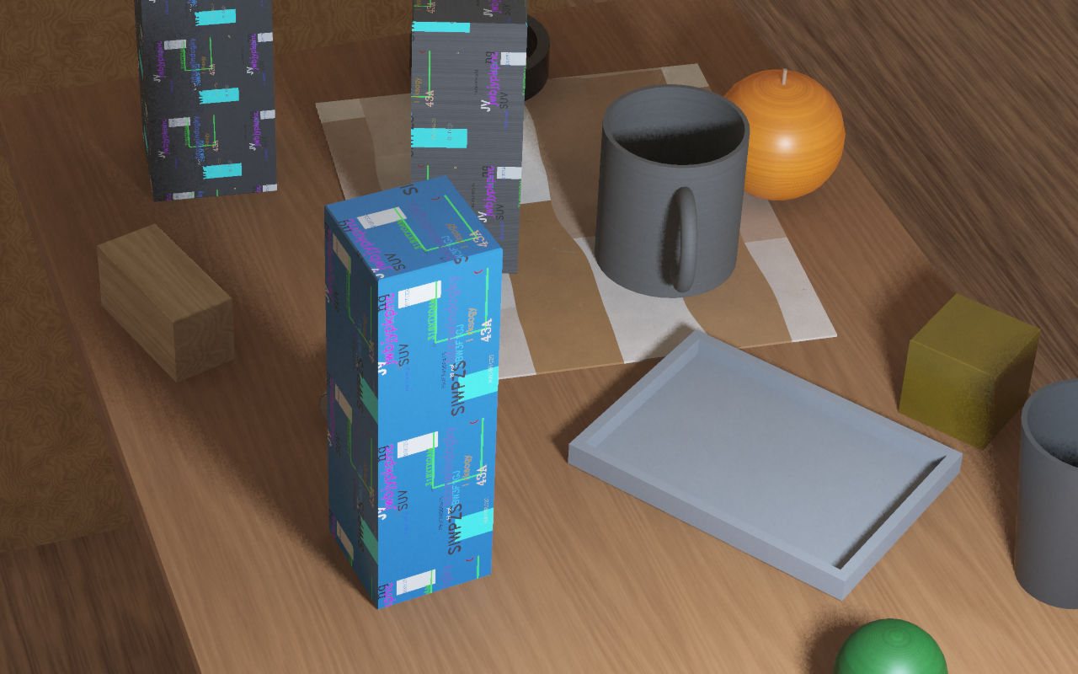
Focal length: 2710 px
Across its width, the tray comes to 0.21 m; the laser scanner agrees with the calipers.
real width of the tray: 0.21 m.
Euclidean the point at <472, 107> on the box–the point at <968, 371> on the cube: 0.37 m.
